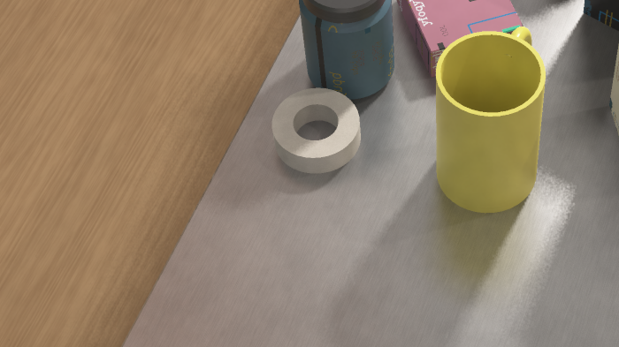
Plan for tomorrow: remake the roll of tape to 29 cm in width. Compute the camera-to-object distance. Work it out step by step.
True span ≈ 6.1 cm
Edges: (272, 131), (360, 131)
Apparent span = 360 − 272 = 88 px
Focal length ≈ 1400 px
Distance = focal length × true span / apparent span = 1400 × 6.1 / 88 = 97.0 cm
